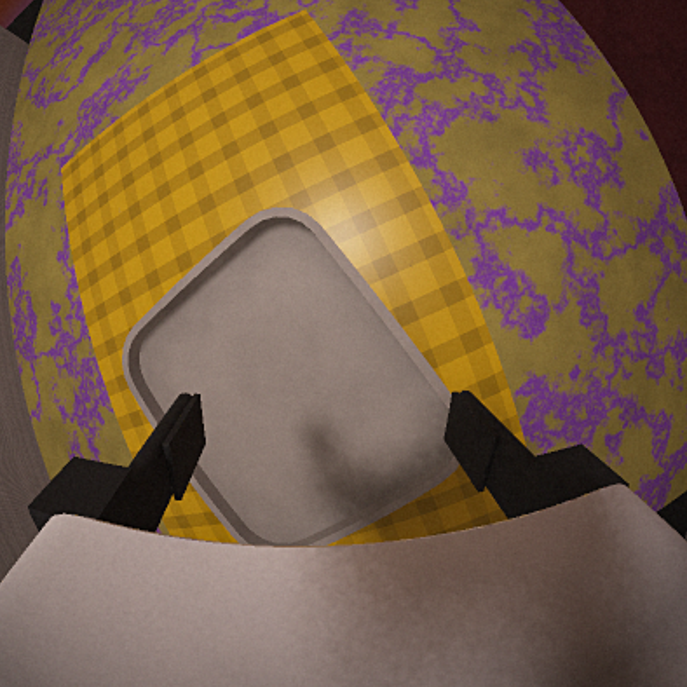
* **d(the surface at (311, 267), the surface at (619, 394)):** 26.2 centimetres
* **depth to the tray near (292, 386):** 24.7 centimetres
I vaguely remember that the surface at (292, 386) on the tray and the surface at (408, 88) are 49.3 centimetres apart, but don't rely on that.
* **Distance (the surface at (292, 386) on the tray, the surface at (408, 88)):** 24.6 centimetres
